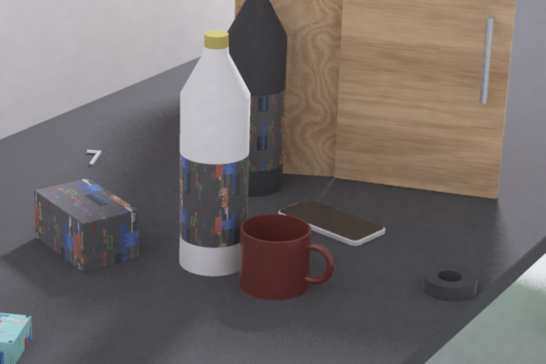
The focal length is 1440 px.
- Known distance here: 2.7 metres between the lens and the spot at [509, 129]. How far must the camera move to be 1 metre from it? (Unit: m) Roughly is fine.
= 1.7
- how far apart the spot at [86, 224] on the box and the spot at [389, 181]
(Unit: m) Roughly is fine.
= 0.6
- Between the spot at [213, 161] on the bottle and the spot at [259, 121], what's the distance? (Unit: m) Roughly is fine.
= 0.3
